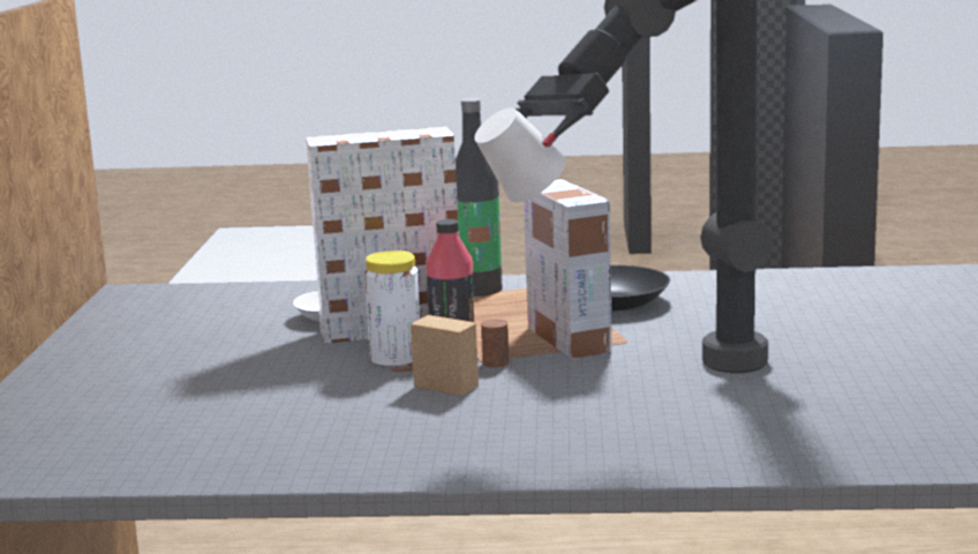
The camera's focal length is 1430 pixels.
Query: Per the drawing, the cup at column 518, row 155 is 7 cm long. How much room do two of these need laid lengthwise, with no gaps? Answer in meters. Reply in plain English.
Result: Going by the figure you gave, it's 0.14m.
